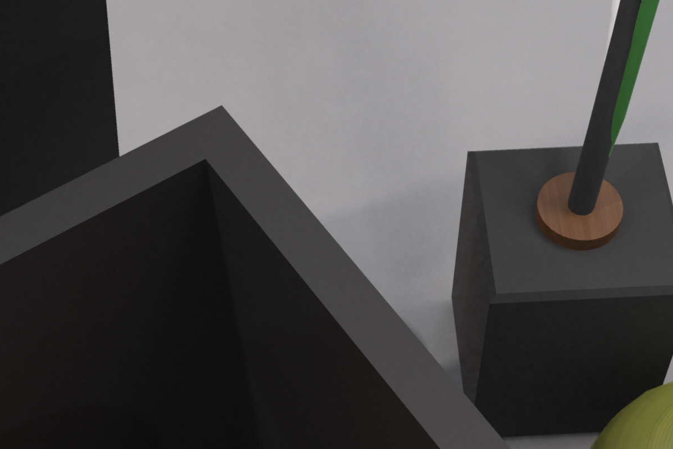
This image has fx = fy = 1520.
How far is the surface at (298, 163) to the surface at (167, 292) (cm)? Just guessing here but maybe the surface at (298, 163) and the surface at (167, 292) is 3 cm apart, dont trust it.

19.3 centimeters

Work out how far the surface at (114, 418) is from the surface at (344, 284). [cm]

10.5 centimeters

